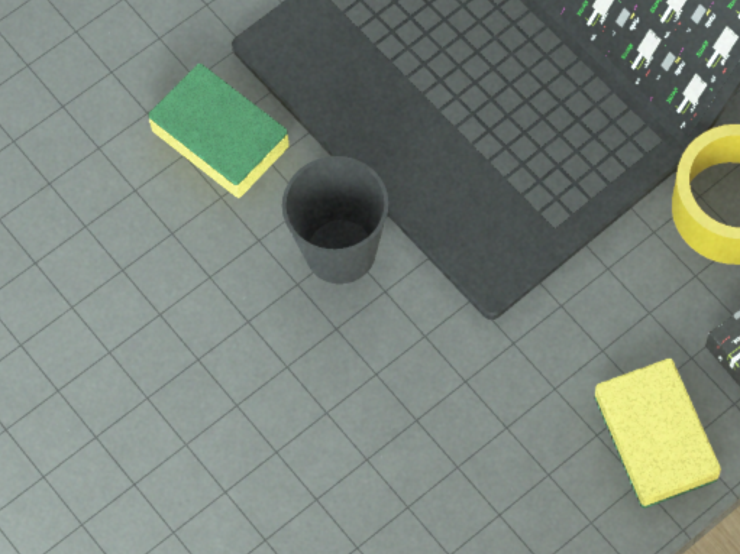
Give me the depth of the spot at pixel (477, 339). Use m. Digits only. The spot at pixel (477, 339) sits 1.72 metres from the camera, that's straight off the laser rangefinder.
1.72
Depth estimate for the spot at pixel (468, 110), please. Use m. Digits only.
1.78
